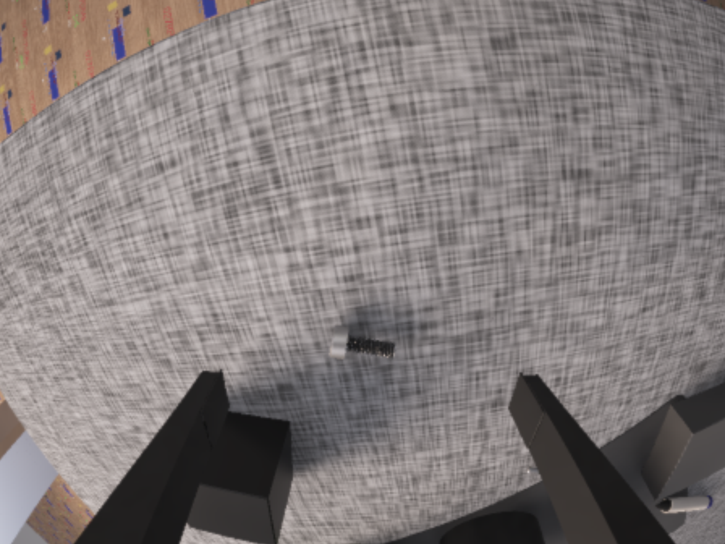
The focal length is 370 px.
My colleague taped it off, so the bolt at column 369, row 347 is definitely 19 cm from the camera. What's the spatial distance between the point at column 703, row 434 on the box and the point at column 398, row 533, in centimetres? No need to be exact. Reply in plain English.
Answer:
28 cm
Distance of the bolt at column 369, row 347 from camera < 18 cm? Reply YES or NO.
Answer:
NO
